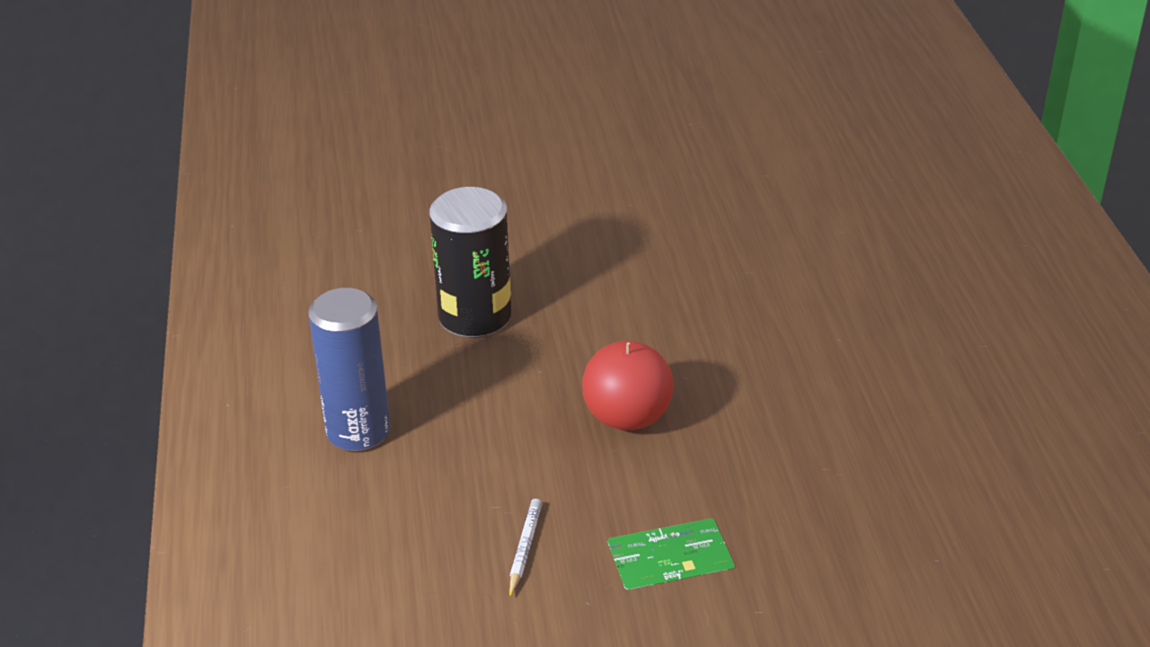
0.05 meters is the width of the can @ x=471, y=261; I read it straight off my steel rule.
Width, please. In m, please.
0.05 meters.
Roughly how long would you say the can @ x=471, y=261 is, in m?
0.1 meters.
